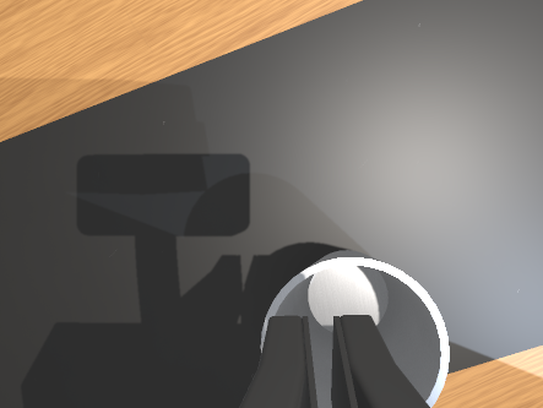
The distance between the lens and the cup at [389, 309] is 278 millimetres.
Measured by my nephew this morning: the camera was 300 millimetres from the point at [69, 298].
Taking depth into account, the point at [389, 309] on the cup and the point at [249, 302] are 74 millimetres apart.
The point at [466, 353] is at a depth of 275 millimetres.
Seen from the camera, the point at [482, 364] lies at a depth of 274 millimetres.
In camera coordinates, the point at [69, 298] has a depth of 300 millimetres.
